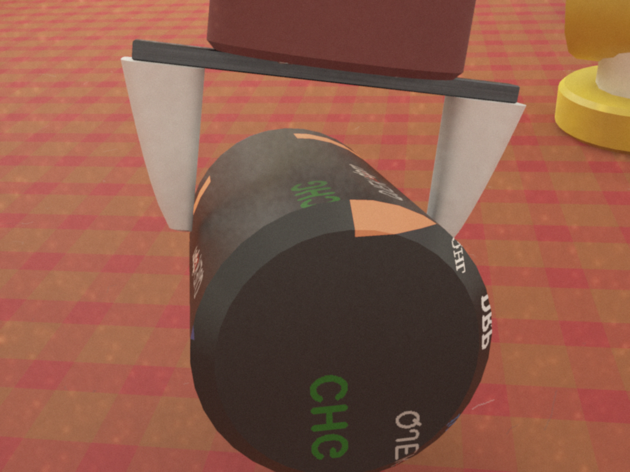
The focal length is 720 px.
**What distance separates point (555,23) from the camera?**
About 925 millimetres.

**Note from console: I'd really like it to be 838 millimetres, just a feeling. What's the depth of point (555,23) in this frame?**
About 925 millimetres.

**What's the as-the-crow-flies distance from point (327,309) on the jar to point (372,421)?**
About 35 millimetres.

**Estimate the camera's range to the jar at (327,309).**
About 181 millimetres.

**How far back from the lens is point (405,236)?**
About 179 millimetres.

